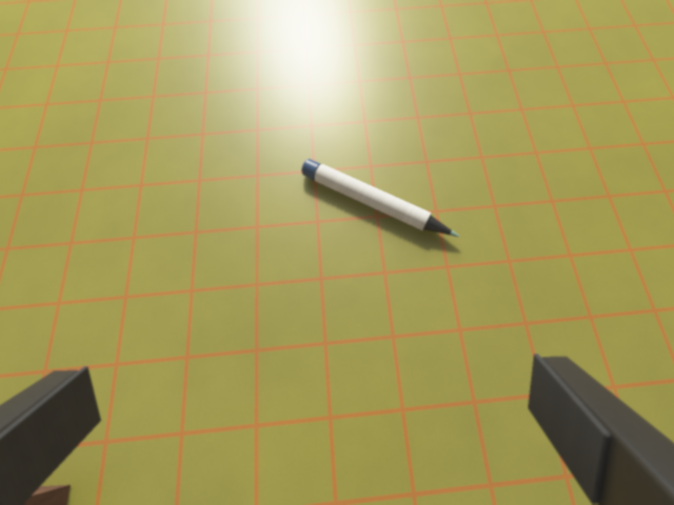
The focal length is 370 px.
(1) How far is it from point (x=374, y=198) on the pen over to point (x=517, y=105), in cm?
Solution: 11 cm
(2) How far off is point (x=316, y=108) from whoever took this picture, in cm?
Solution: 22 cm
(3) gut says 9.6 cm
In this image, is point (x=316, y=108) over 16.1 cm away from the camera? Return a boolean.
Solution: True
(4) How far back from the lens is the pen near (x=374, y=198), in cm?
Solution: 18.6 cm
